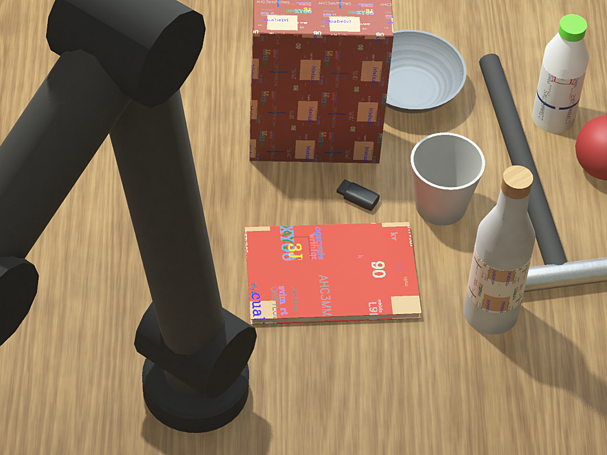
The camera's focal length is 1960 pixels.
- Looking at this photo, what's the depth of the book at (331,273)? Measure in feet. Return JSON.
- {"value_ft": 7}
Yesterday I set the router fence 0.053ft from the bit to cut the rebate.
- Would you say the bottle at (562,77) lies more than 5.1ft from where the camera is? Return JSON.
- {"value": true}
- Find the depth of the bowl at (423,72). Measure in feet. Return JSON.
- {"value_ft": 7.7}
